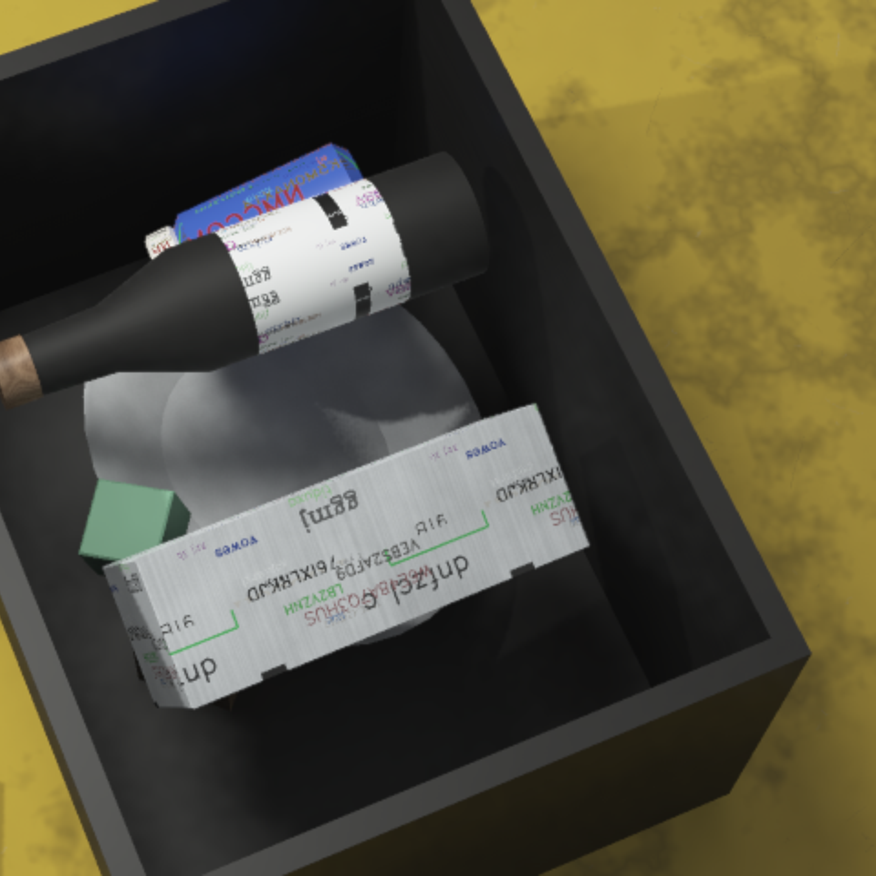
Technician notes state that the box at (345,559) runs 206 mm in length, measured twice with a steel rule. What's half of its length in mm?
103
